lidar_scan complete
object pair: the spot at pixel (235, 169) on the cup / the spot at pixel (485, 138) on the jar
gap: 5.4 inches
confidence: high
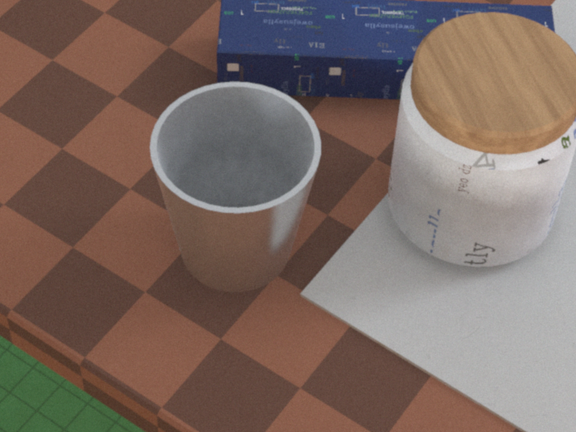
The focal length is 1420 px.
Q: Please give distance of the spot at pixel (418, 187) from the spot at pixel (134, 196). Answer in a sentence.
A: I get 5.9 inches.
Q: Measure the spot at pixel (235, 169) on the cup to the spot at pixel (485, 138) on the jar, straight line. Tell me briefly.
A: 5.4 inches, as you mentioned.
